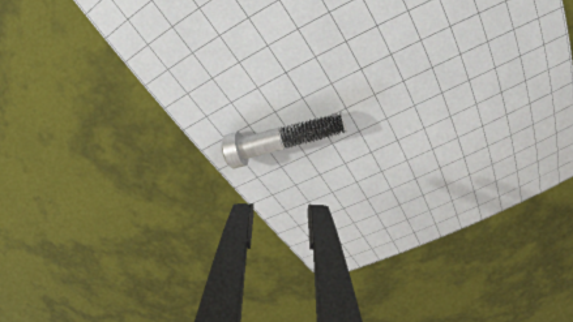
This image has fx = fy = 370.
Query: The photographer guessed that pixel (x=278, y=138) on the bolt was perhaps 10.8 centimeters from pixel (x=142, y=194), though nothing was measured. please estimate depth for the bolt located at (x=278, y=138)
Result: 18.4 centimeters
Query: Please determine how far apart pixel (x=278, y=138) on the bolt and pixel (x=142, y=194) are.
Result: 10.7 centimeters
